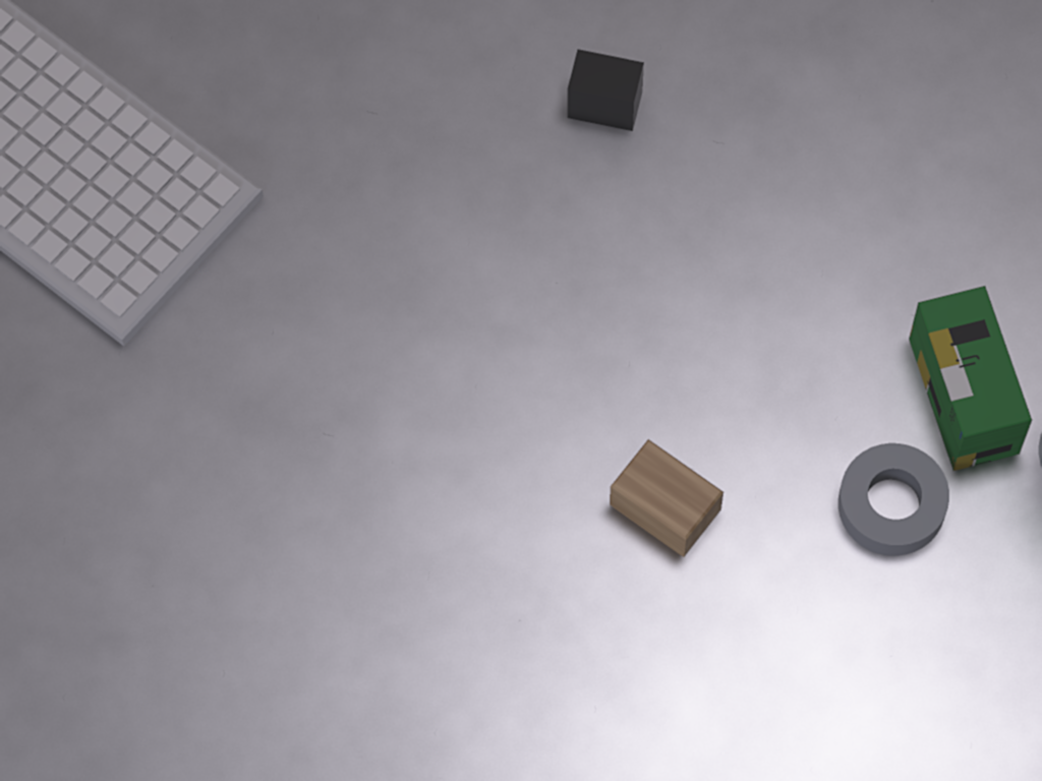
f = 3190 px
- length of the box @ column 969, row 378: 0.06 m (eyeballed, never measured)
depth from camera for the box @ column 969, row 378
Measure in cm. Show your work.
Physical size ≈ 10.3 cm
Opposite edges: (942, 296), (997, 459)
Size in the image = √((997 - 942)² + (459 - 296)²) = 172 px
Distance from the camera = focal length × physical size / size in the image = 3190 × 10.3 / 172 = 191.0 cm
